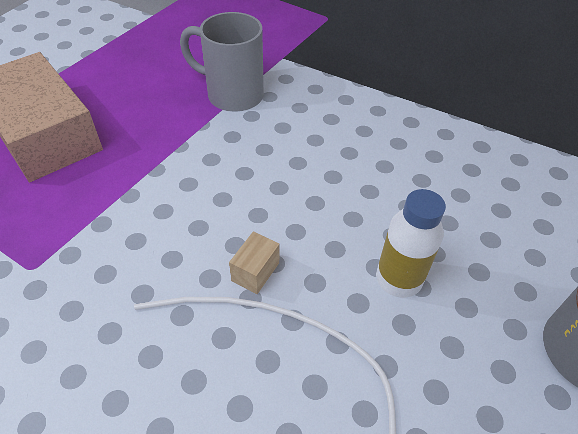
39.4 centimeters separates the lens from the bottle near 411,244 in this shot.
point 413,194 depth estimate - 39 centimeters
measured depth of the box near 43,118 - 50.9 centimeters
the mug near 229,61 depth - 55.5 centimeters
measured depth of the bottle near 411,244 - 39.4 centimeters
